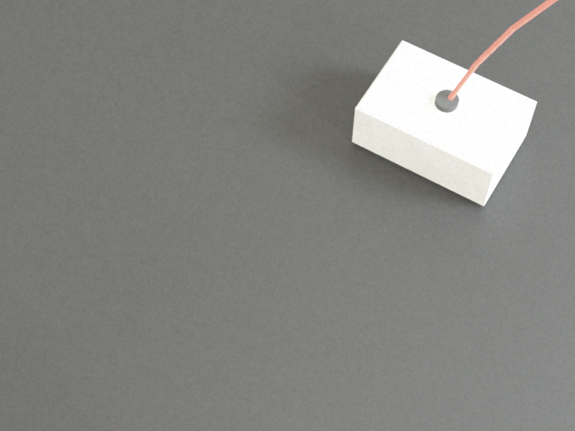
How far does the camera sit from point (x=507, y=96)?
Roughly 77.4 cm.
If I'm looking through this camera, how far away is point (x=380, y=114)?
Roughly 76.7 cm.
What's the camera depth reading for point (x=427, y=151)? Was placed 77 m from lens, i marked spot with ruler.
It looks closer to 76.6 cm, so I'd double-check that 77 m.
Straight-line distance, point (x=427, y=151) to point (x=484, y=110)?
Roughly 4.8 cm.
